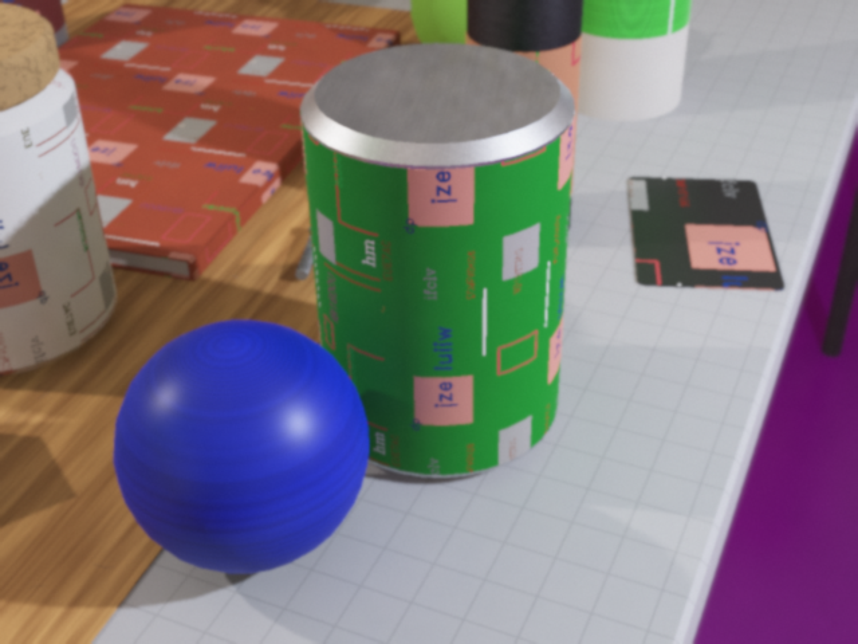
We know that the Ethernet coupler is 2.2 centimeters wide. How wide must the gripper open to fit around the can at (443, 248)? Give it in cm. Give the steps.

Distance from the camera: about 32.4 cm
Endpoints: (314, 260), (566, 260)
Span in the image = 566 - 314 = 252 px
Focal length: about 1160 px
Actual span = distance from the camera * span in the image / focal length = 32.4 * 252 / 1160 = 7.0 cm
